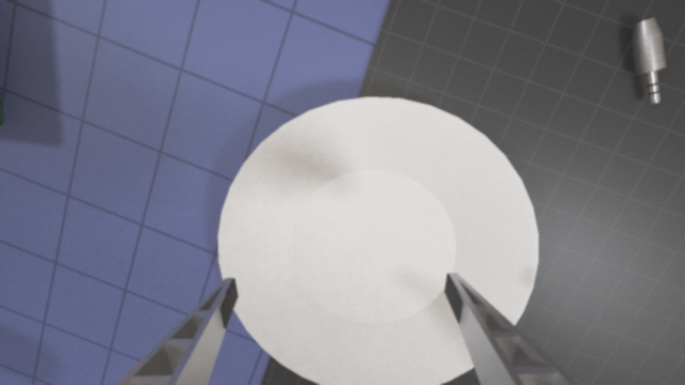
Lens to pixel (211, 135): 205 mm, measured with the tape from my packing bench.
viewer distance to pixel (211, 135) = 205 mm.
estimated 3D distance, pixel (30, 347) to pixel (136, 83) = 220 mm.
